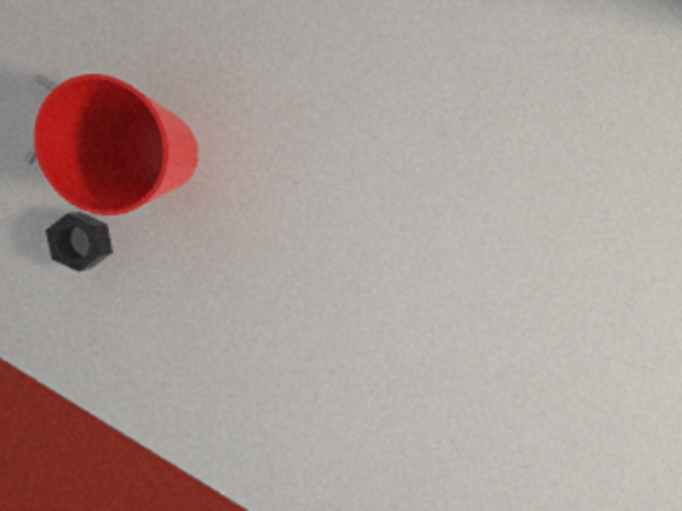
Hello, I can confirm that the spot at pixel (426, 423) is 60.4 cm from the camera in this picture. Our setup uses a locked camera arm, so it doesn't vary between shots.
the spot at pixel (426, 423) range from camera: 60.4 cm
